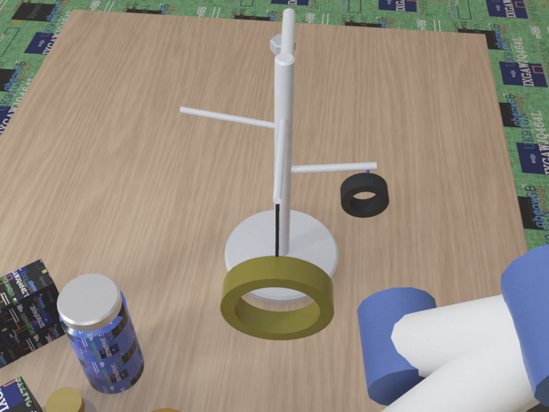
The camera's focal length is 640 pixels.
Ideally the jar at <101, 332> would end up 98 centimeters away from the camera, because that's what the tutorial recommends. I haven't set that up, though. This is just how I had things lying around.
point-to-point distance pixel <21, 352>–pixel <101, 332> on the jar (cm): 16.6
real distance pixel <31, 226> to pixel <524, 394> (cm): 65.5
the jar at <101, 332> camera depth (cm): 57.1
